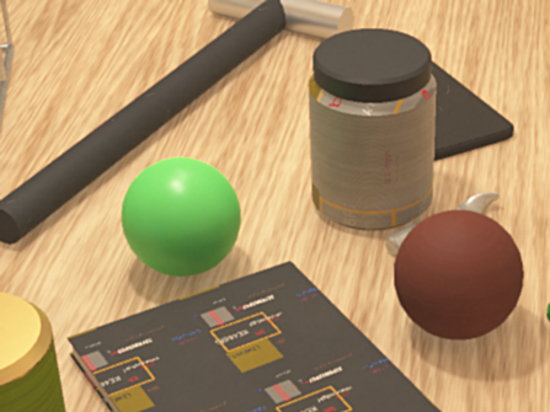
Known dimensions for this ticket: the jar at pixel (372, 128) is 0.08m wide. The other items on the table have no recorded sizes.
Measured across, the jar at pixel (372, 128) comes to 0.08m.
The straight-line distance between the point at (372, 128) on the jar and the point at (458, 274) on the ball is 0.14m.
